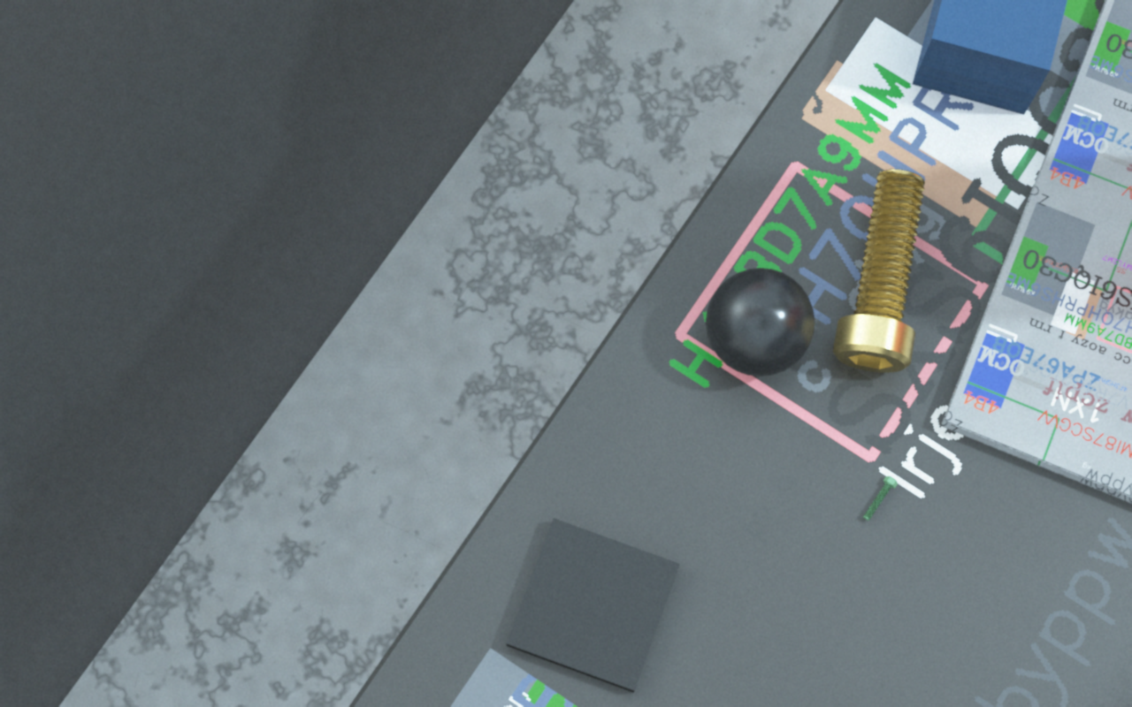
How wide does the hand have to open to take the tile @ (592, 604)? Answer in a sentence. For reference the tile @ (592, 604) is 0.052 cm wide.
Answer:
That 0.052 cm doesn't fit this picture. I'd estimate 0.052 m.
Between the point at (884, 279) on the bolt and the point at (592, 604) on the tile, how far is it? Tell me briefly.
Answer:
Just about 0.172 m.
